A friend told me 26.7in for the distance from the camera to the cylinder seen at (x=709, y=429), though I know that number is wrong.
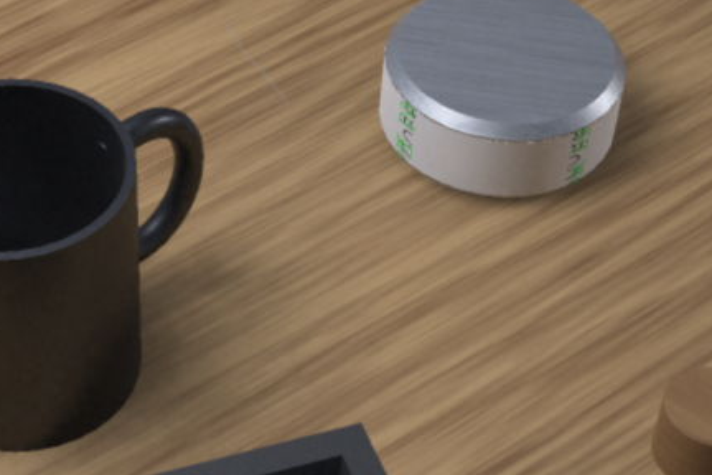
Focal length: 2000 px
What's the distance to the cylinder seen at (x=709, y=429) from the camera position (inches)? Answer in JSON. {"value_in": 24}
